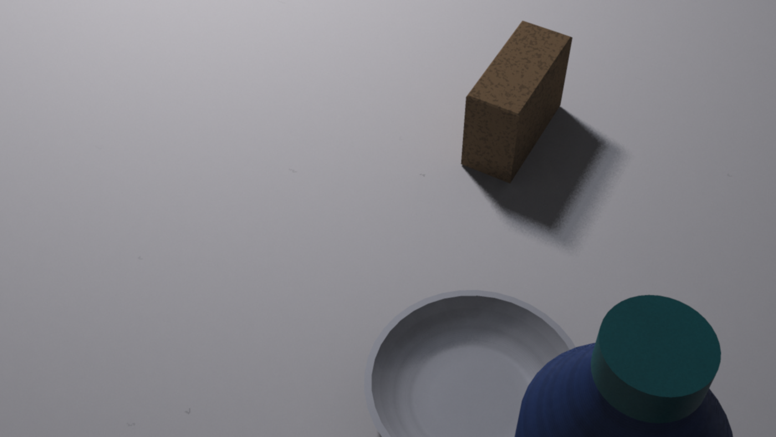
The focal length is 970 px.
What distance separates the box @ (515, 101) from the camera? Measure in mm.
Around 452 mm
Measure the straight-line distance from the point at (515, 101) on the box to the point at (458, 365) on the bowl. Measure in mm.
Around 127 mm
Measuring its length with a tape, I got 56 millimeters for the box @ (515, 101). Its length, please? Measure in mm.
56 mm
